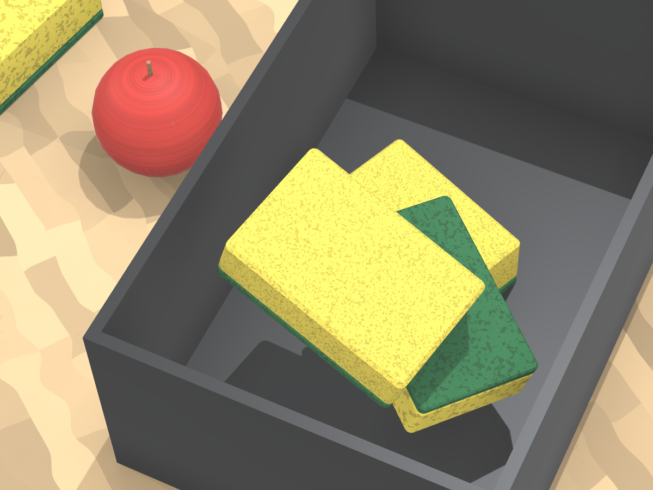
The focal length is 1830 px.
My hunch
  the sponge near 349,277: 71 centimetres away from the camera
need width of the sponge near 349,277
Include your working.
Depth ≈ 83.2 cm
Opposite edges: (260, 204), (437, 348)
Span in pixels = sqrt((437 - 260)^2 + (348 - 204)^2) = 228 px
Real span = depth * span in pixels / focal length = 83.2 * 228 / 1830 = 10.4 cm
